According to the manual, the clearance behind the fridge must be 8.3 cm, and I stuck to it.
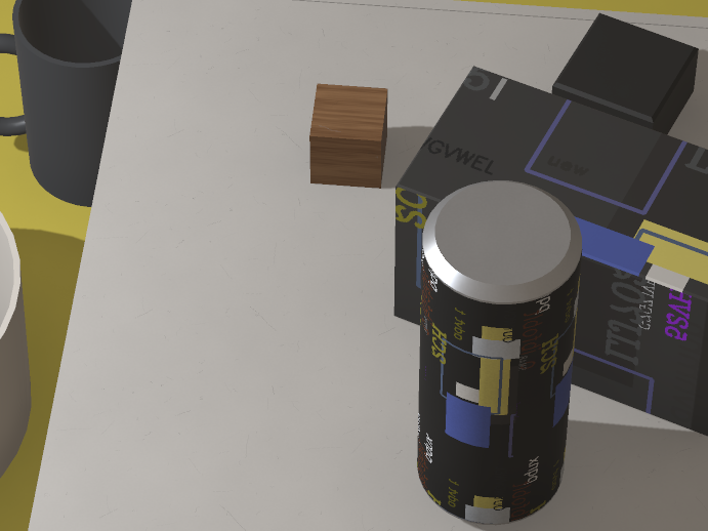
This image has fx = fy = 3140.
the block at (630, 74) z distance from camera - 122.7 cm
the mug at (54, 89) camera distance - 155.3 cm
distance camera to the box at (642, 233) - 111.2 cm
